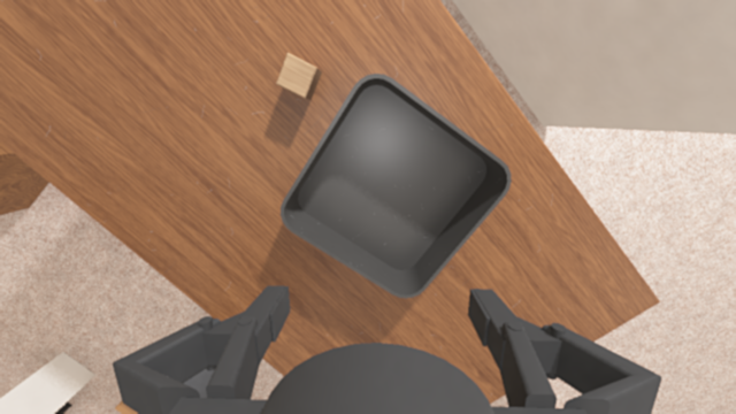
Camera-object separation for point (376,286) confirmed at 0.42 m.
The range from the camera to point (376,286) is 0.42 m.
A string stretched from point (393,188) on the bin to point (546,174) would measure 0.19 m.
